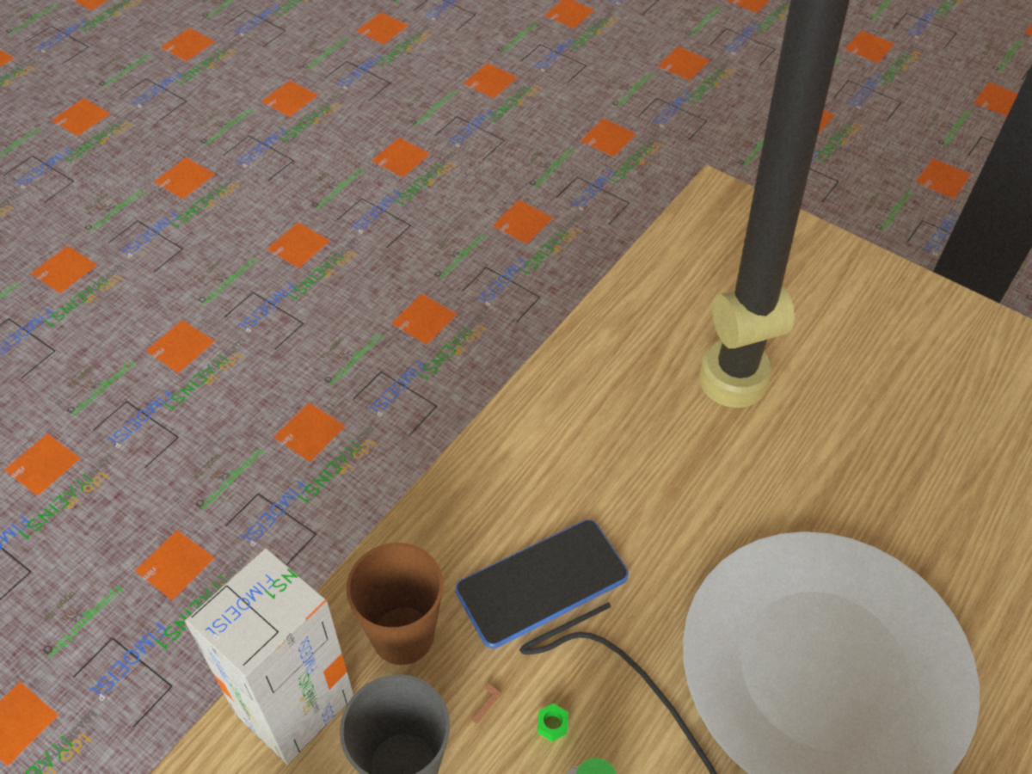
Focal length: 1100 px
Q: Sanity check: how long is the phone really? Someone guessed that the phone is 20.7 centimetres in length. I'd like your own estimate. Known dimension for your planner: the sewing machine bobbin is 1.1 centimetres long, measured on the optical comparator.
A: 15.2 centimetres
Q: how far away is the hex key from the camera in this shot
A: 96.4 centimetres
